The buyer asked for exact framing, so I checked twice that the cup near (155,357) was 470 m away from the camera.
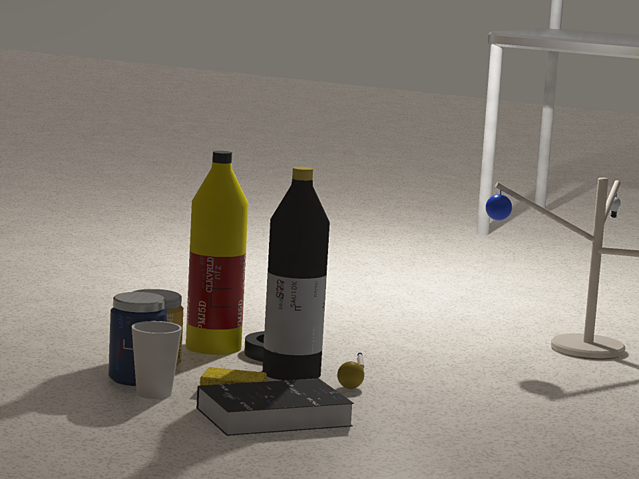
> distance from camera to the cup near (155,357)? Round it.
That 470 m doesn't fit this picture. I'd estimate 2.2 m.
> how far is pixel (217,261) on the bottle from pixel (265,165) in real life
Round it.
~2.1 m
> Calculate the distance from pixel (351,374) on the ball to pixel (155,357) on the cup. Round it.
~0.3 m
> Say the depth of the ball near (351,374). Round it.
~2.3 m
